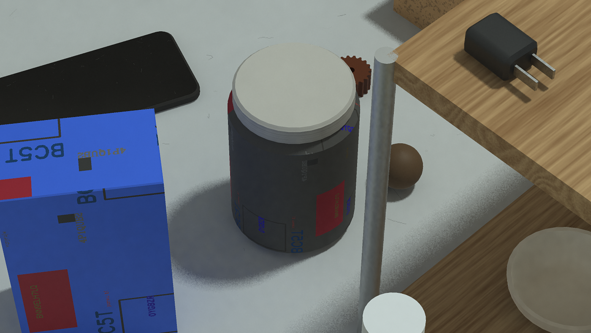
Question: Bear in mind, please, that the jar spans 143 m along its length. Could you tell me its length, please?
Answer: That 143 m doesn't fit this picture. I'd estimate 143 mm.

